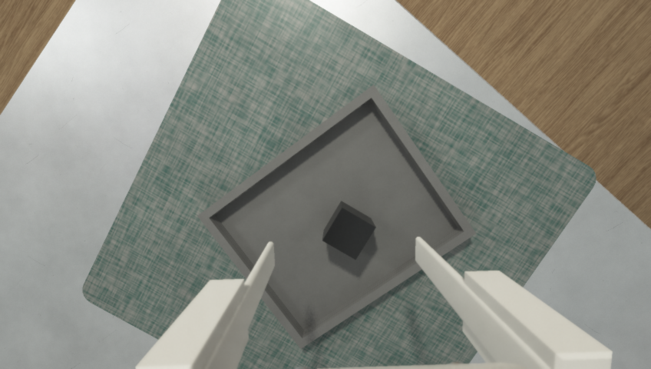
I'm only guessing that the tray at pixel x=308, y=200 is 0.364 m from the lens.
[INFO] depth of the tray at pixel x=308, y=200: 0.271 m
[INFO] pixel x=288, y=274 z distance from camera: 0.28 m
